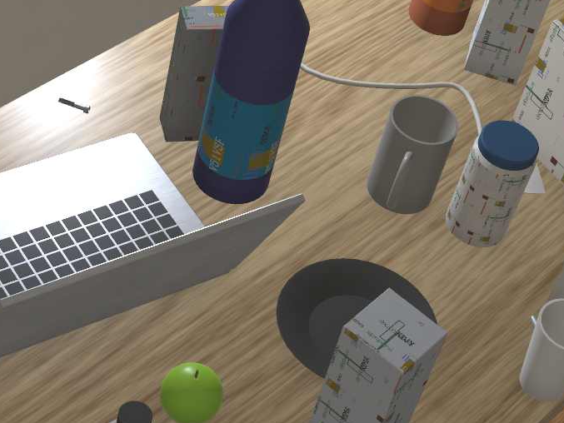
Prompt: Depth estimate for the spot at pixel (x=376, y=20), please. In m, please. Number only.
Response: 2.05

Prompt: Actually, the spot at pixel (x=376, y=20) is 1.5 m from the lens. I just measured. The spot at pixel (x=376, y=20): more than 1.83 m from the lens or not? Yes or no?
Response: No

